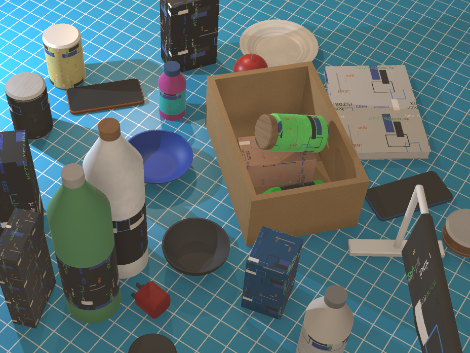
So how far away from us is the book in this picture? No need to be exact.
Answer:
149 cm
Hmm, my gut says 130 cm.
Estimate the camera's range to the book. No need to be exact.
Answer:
149 cm
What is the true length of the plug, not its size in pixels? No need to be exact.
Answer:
6 cm
